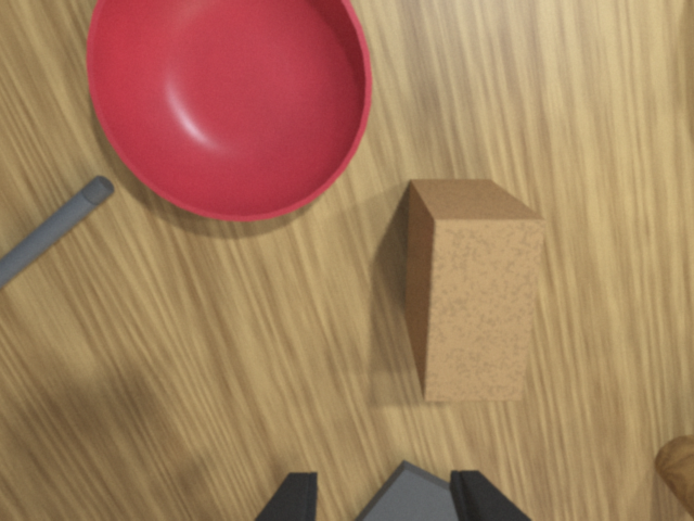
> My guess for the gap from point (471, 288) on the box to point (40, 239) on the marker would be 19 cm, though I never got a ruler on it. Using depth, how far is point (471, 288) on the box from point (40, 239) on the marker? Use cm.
I'd say 24 cm.
